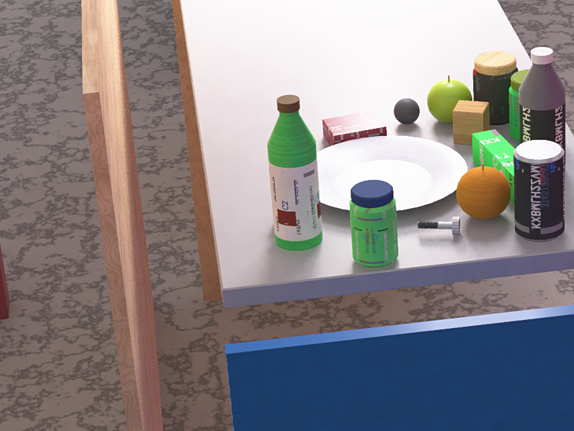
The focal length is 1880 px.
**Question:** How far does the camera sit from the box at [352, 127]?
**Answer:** Depth: 2.78 m.

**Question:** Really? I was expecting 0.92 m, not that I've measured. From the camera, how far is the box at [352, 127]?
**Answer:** 2.78 m or so.

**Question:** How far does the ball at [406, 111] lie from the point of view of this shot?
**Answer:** Maybe 2.82 m.

